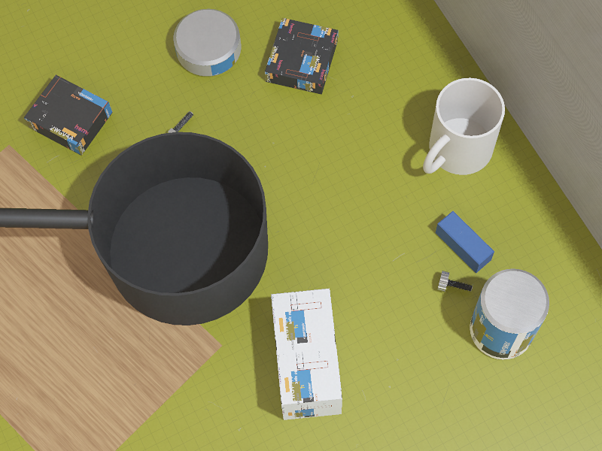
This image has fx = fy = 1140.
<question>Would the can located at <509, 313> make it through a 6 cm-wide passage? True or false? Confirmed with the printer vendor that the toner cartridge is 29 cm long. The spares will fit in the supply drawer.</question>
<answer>False.</answer>
